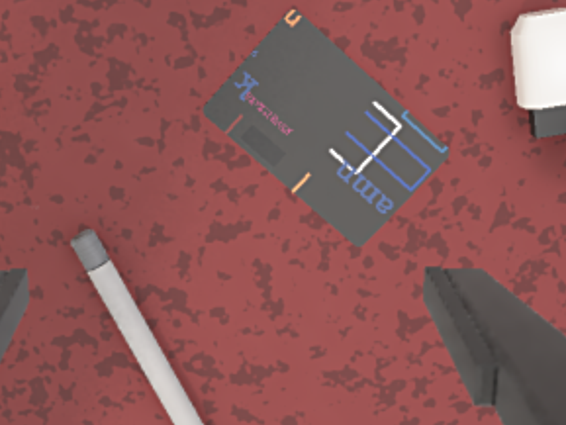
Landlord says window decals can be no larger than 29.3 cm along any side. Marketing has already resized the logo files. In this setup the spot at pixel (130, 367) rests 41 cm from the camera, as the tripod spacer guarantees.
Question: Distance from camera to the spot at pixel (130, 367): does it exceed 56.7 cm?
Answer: No

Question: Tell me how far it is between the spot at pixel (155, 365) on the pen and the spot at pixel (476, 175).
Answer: 15.1 cm

